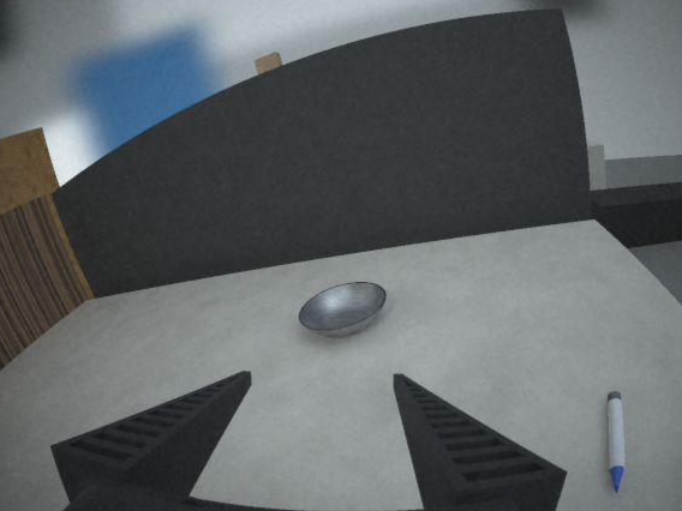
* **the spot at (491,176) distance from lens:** 60.9 cm.
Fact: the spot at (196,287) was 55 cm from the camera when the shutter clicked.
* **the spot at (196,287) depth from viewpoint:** 55 cm.
